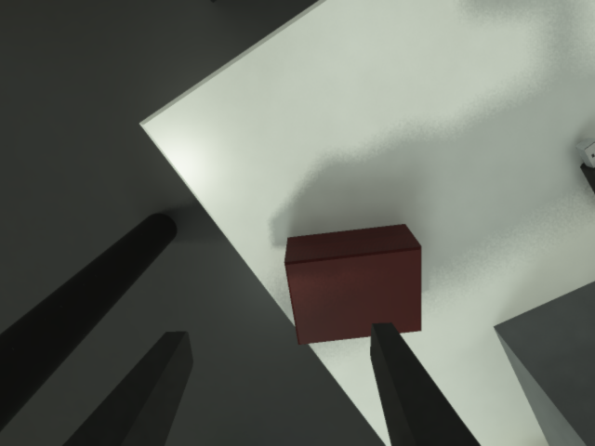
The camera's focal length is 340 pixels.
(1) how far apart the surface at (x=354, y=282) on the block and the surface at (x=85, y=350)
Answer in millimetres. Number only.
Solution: 1260
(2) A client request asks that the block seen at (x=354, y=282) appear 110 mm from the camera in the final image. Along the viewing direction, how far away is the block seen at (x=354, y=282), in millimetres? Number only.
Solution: 159
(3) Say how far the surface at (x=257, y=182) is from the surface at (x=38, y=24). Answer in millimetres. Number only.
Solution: 927
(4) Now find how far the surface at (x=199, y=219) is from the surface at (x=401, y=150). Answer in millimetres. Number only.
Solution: 847
